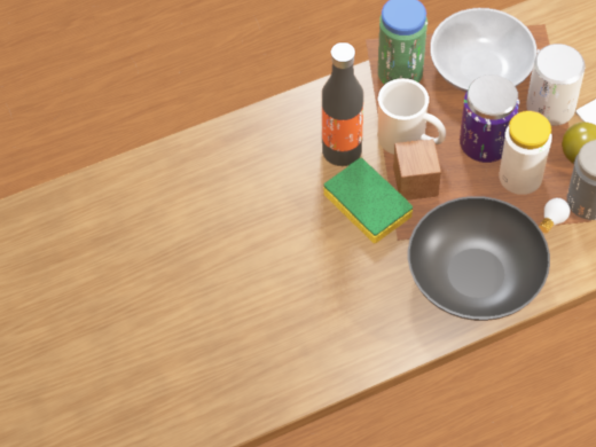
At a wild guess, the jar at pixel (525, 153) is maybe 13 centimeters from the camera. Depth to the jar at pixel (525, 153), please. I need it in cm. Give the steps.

True size: about 6.0 cm
Opposite edges: (504, 148), (545, 156)
Size in pixels = sqrt((545 - 504)^2 + (156 - 148)^2) = 42 px
Focal length: about 1510 px
Distance from the camera = focal length * true size / size in pixels = 1510 * 6.0 / 42 = 215.7 cm
